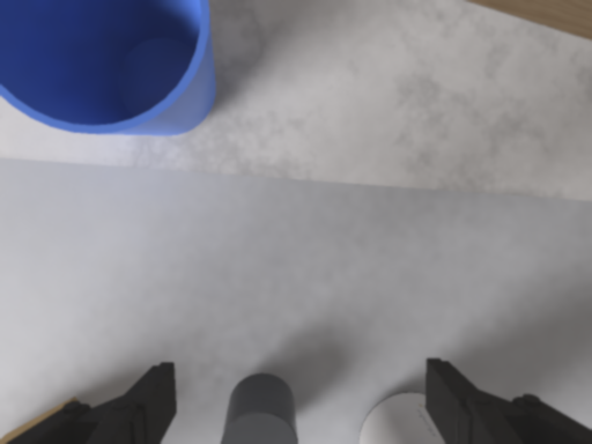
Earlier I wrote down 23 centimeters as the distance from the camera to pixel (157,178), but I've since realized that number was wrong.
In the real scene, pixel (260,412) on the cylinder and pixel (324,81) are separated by 20 centimeters, point to point.
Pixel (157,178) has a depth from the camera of 22 centimeters.
